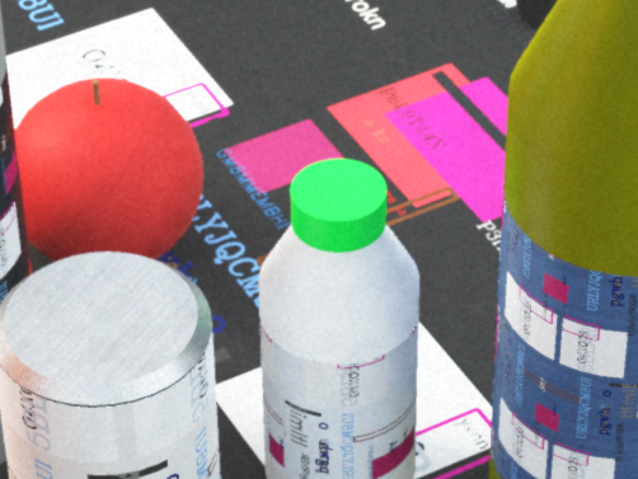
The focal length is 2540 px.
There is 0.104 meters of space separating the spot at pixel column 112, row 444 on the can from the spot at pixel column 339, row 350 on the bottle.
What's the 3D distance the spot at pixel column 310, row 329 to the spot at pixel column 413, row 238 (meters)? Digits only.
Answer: 0.193
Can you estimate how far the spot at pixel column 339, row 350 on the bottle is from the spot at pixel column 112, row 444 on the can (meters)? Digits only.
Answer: 0.104
